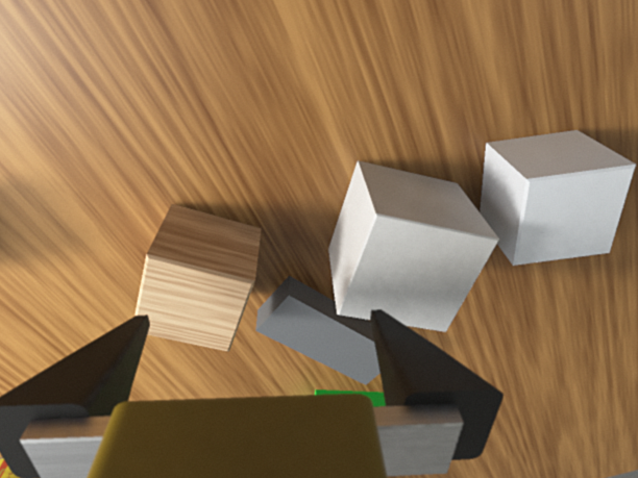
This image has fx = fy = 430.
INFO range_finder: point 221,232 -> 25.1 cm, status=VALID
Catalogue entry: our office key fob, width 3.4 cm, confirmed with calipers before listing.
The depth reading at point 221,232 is 25.1 cm.
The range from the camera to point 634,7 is 21.4 cm.
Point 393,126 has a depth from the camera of 24 cm.
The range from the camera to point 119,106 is 22.6 cm.
